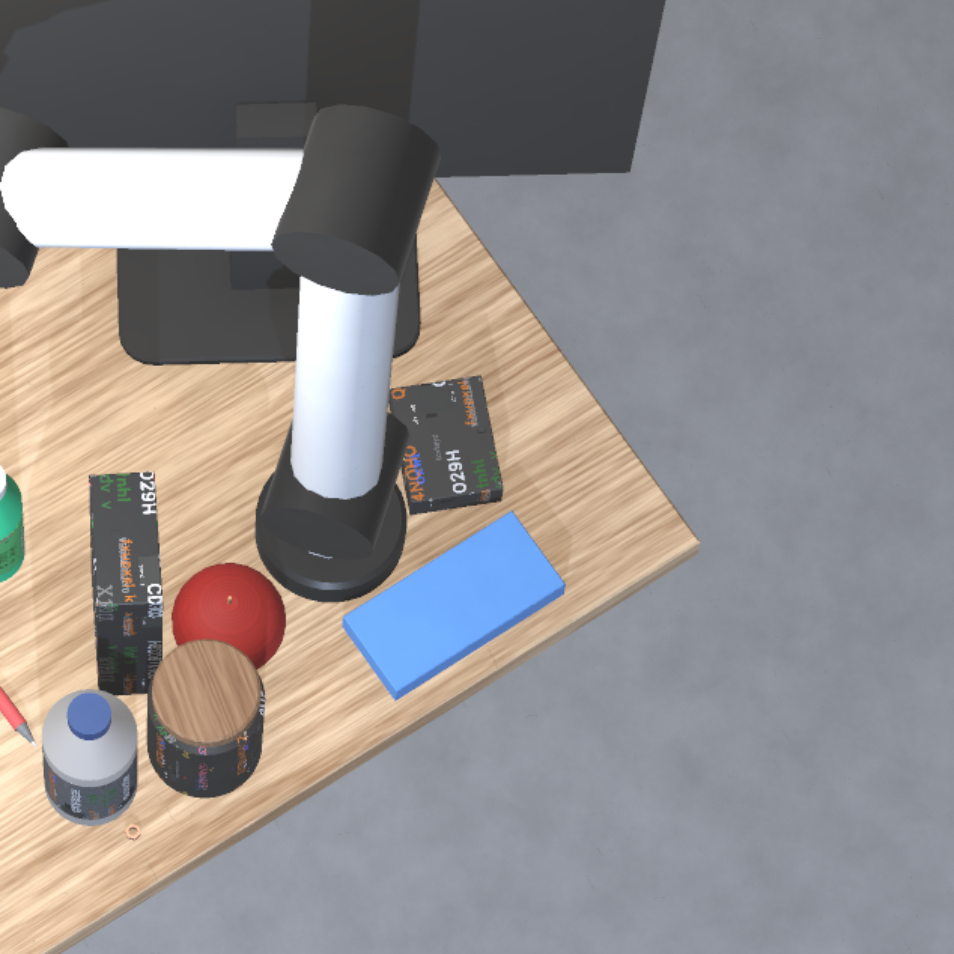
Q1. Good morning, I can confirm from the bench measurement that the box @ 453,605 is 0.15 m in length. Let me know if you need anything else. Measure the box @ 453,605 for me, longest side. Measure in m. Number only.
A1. 0.15

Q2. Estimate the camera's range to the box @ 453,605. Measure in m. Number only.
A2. 3.97

